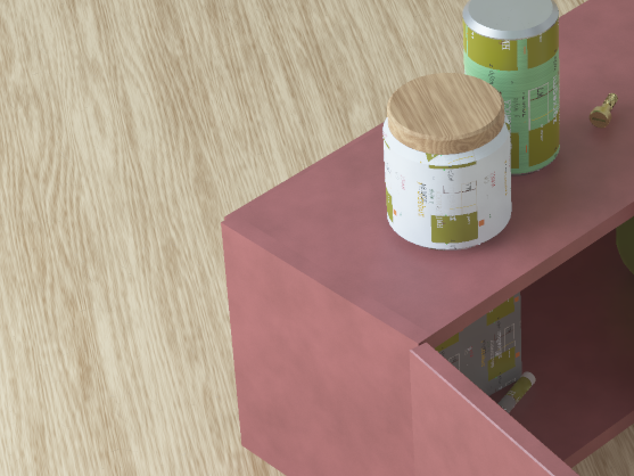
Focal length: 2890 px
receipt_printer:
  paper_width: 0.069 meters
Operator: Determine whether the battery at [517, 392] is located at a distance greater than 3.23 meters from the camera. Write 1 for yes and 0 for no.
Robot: 0
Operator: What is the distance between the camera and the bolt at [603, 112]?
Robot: It's roughly 2.06 meters from the lens.
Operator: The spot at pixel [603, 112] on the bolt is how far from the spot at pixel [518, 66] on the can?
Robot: 0.12 meters
